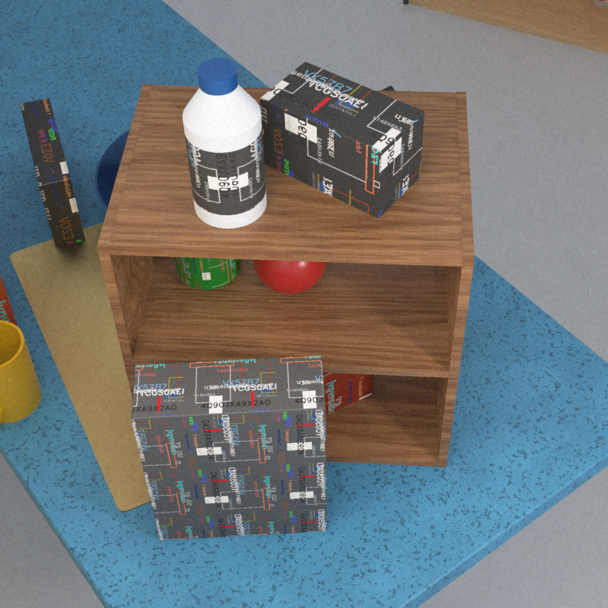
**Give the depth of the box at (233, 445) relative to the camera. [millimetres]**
922 millimetres

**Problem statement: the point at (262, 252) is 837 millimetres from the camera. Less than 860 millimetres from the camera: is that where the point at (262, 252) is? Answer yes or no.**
yes

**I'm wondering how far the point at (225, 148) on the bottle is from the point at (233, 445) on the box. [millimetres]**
250 millimetres

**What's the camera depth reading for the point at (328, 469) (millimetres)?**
1042 millimetres

